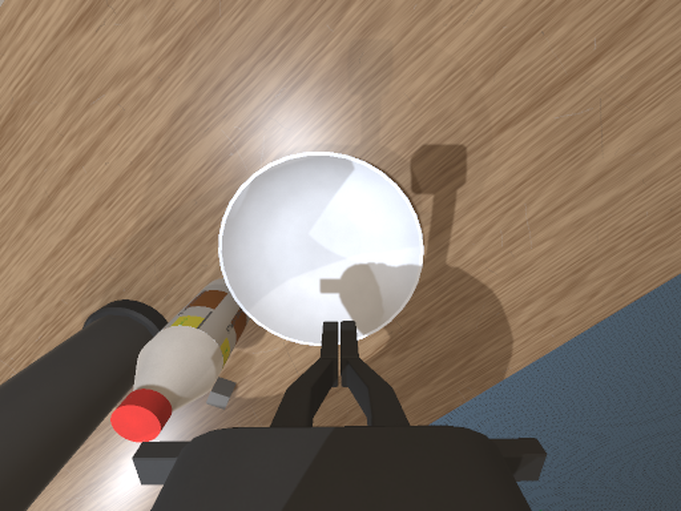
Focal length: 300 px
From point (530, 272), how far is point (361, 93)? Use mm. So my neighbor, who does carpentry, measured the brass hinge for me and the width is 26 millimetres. ~251 millimetres
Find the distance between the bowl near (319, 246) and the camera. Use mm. ~304 millimetres
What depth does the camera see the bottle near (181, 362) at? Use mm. ~208 millimetres
